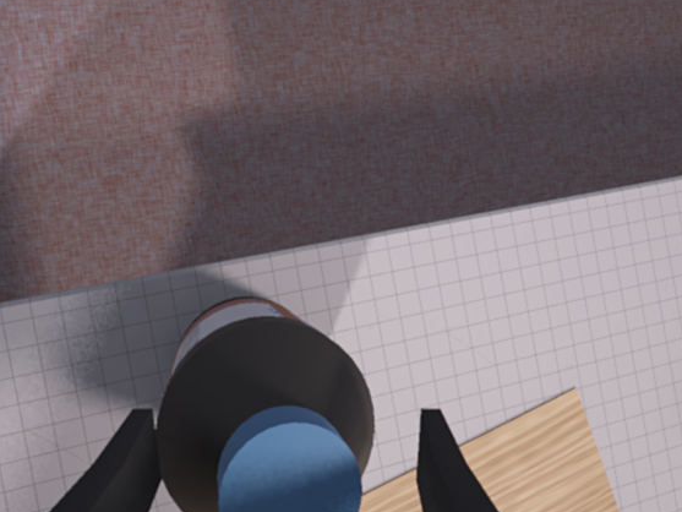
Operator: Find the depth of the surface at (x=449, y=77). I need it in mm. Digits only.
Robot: 1073
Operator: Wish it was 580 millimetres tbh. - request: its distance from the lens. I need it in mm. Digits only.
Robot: 1073
